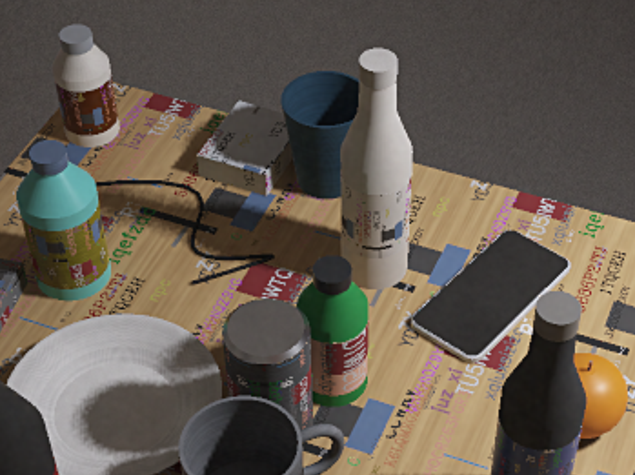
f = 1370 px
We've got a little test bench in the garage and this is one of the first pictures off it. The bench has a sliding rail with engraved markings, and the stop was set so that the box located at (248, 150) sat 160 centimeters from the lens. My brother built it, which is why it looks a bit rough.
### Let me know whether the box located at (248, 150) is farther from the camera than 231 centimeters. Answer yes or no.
no

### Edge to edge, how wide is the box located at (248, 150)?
approx. 10 centimeters

